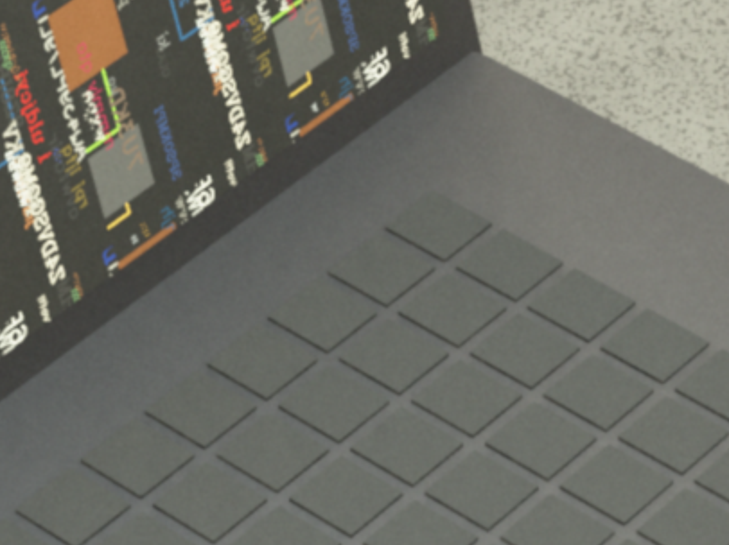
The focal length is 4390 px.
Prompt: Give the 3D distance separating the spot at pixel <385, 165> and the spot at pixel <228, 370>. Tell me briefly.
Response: Roughly 7.4 cm.

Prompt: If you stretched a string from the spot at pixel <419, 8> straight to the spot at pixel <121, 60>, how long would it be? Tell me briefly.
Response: Around 9.1 cm, point to point.

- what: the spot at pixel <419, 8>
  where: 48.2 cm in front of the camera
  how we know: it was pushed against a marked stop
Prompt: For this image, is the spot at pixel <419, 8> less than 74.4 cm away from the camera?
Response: yep

